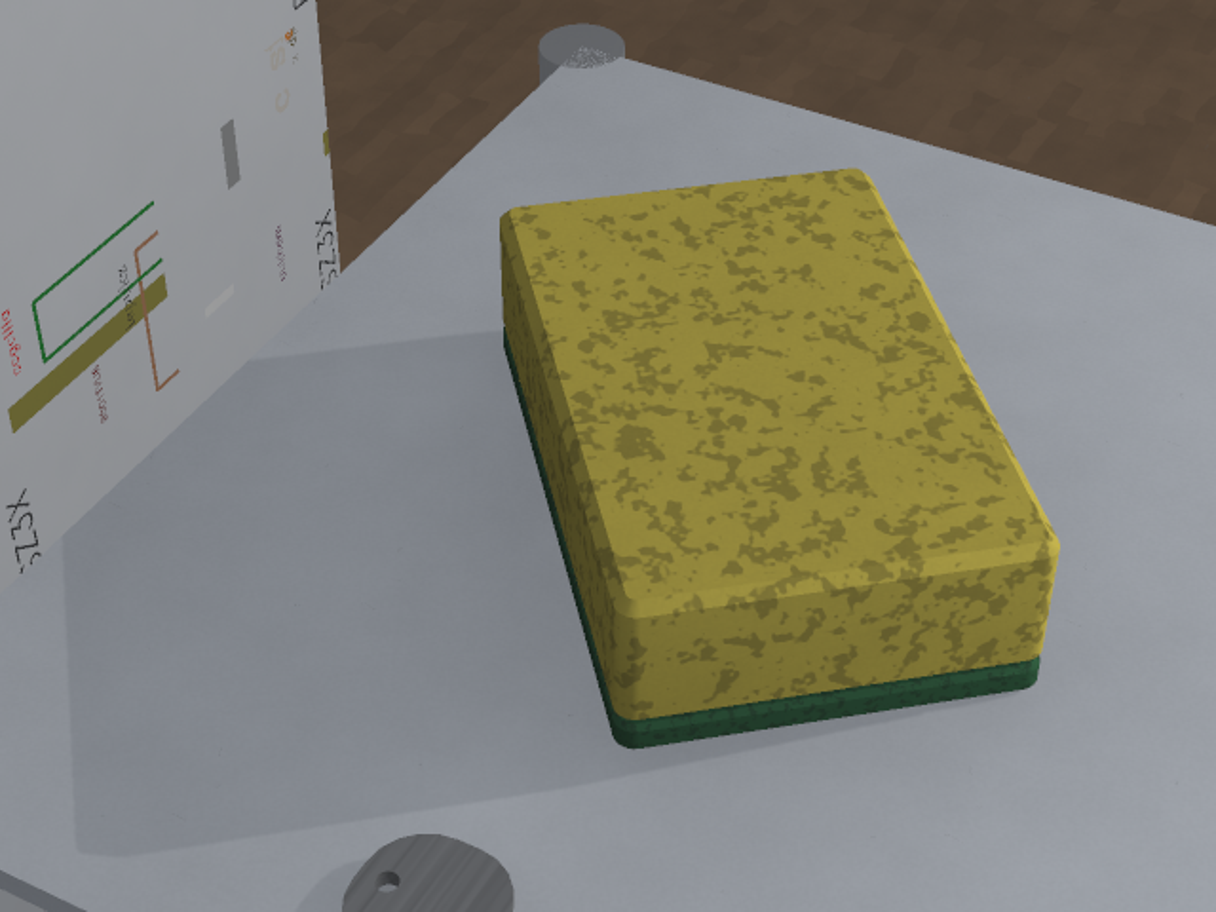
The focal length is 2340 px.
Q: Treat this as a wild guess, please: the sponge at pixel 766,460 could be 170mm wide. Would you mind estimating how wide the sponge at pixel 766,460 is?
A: Approx. 81mm.
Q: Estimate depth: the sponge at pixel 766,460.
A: Approx. 388mm.
